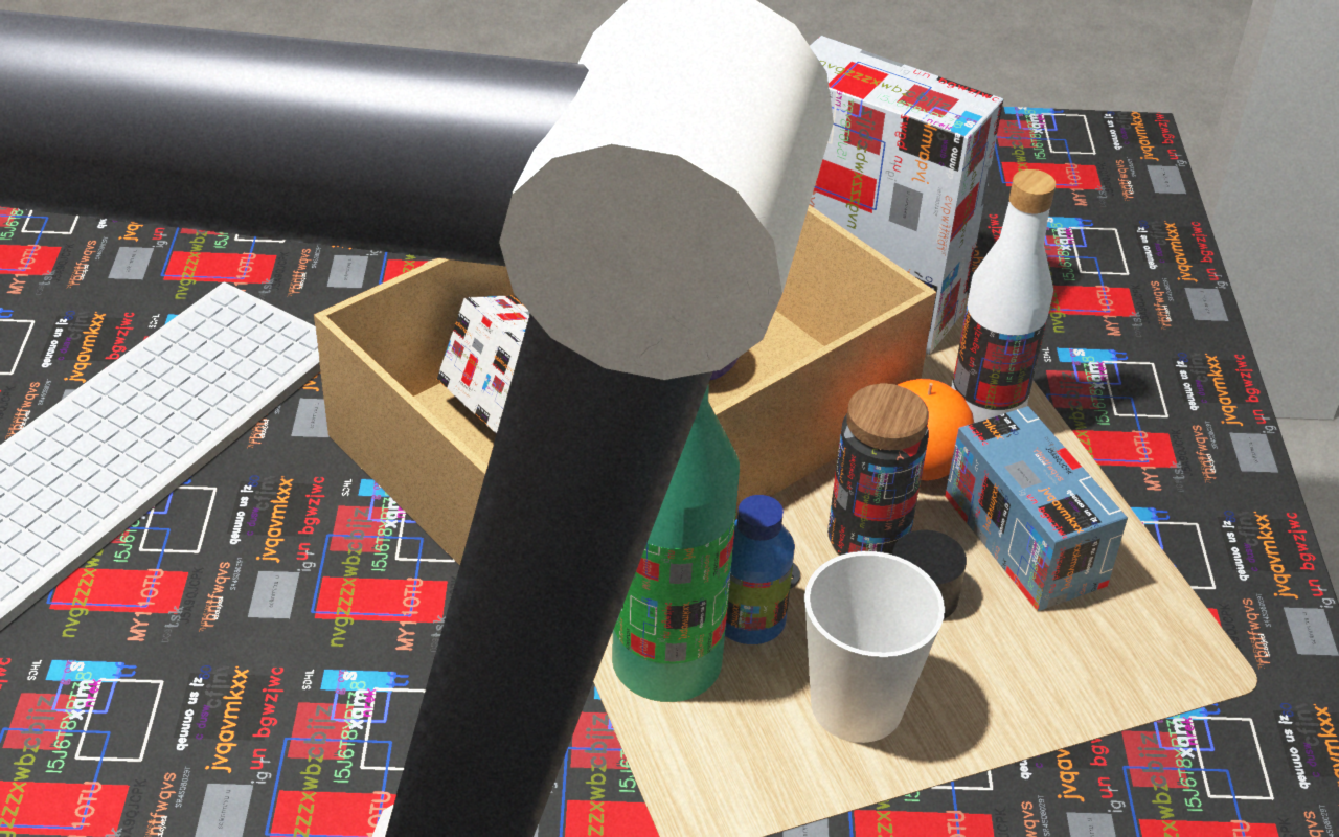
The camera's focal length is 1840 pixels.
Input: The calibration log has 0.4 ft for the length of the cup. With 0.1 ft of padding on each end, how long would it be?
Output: 0.6 ft
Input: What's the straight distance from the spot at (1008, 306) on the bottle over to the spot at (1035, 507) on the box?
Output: 0.5 ft
